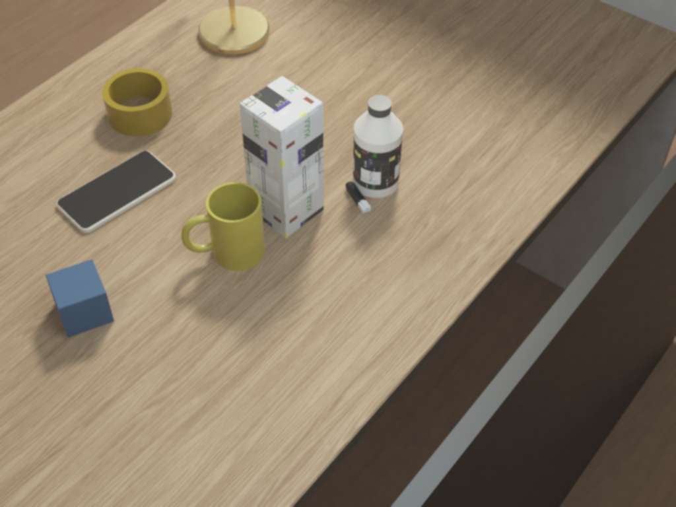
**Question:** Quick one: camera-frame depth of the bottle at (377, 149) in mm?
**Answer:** 1278 millimetres

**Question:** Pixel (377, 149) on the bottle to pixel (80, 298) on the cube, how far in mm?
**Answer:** 416 millimetres

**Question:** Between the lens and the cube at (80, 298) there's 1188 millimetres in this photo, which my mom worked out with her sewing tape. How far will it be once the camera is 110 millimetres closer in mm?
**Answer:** 1078 millimetres

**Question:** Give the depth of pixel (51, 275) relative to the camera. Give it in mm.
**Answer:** 1210 millimetres

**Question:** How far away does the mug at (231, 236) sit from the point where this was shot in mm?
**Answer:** 1241 millimetres

